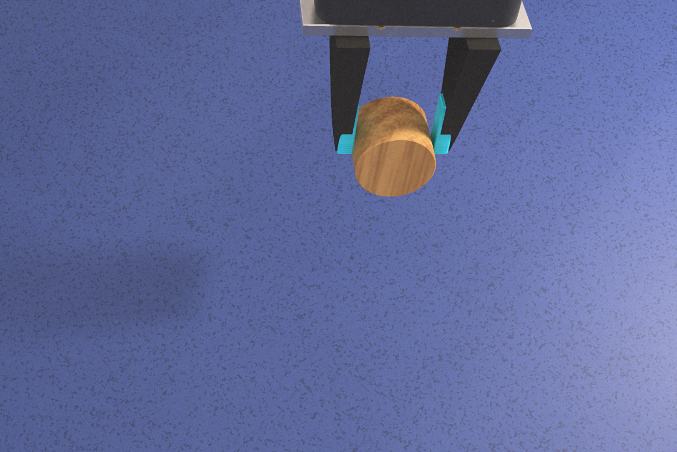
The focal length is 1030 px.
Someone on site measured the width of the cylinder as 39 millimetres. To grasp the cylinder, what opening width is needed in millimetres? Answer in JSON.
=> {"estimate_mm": 39}
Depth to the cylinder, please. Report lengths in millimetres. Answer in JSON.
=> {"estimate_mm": 499}
